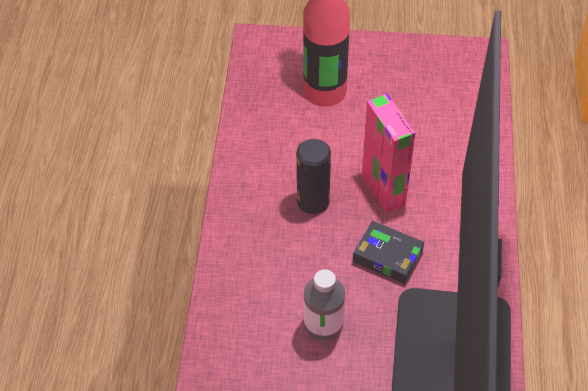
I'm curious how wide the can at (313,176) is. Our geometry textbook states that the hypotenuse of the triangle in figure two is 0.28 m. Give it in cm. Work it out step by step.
Distance from the camera ~ 161.5 cm
Edges: (297, 176), (330, 176)
Apparent span = 330 - 297 = 33 px
Focal length ~ 1050 px
Physical span = distance from the camera * apparent span / focal length = 161.5 * 33 / 1050 = 5.1 cm
